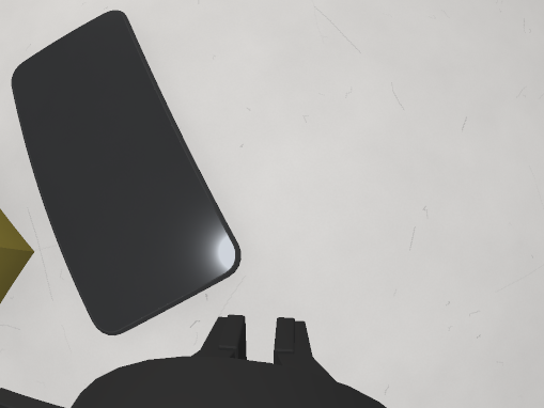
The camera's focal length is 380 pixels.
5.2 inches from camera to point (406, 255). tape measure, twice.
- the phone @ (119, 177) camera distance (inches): 5.1
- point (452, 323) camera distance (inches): 5
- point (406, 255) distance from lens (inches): 5.2
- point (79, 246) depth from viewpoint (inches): 4.9
